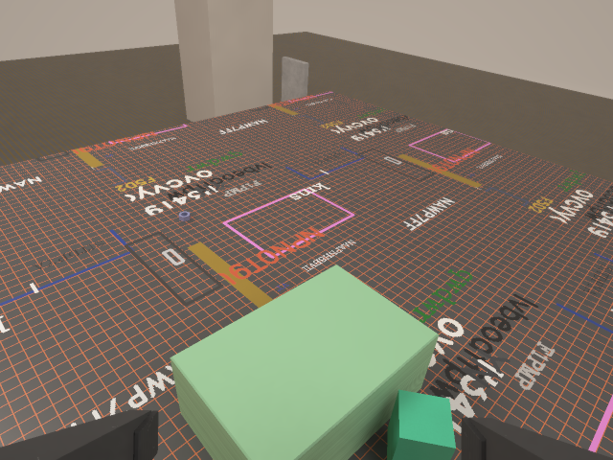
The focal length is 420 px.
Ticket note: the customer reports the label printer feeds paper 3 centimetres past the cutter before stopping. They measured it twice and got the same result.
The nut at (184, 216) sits 39 centimetres from the camera.
